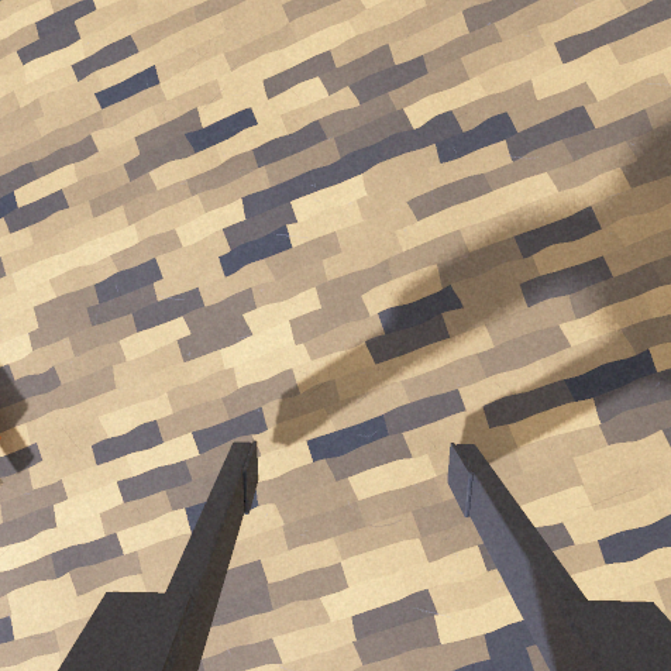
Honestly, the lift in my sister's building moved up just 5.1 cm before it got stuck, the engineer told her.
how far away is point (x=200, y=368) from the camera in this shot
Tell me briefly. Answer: Somewhere near 14.9 cm.
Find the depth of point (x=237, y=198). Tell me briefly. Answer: Depth: 14.8 cm.
